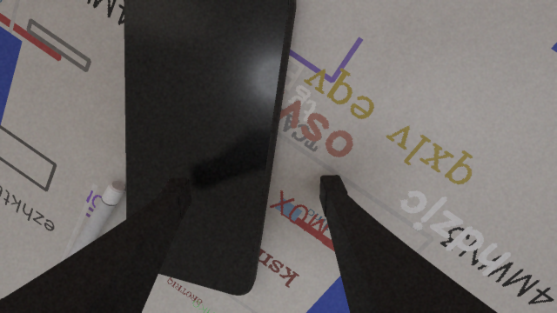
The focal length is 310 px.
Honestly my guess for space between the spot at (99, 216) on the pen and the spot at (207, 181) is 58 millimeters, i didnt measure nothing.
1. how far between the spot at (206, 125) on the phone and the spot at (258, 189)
about 39 millimeters
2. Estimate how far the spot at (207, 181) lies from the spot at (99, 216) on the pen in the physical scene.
about 71 millimeters
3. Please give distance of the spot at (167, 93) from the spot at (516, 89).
about 146 millimeters
